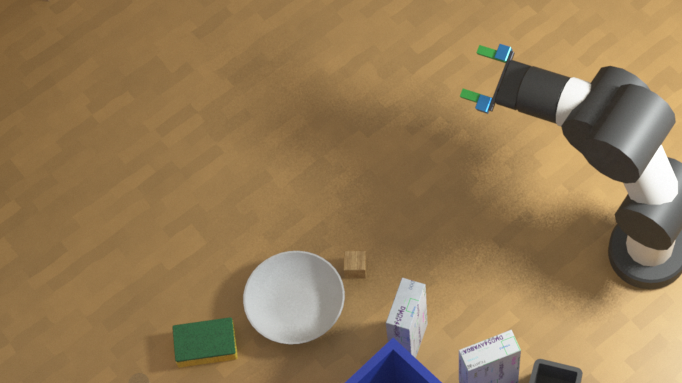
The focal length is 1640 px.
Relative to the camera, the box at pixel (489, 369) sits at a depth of 2.51 meters.
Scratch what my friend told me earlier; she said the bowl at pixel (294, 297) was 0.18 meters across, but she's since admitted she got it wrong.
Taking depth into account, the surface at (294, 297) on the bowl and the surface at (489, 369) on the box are 0.39 meters apart.
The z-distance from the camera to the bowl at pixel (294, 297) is 2.73 meters.
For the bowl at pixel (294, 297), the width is 0.16 meters.
